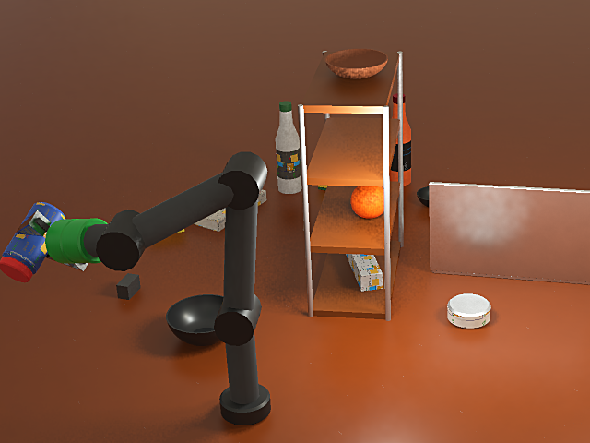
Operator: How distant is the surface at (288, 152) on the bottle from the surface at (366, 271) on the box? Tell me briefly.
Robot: My estimate is 0.53m.
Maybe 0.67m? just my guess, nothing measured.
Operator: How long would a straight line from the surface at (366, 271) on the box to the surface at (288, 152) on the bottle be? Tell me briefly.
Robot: They're about 0.53m apart.
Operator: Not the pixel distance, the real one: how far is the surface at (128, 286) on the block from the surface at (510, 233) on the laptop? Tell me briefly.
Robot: My estimate is 0.81m.
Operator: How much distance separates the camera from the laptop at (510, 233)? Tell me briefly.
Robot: The camera is 2.27m from the laptop at (510, 233).
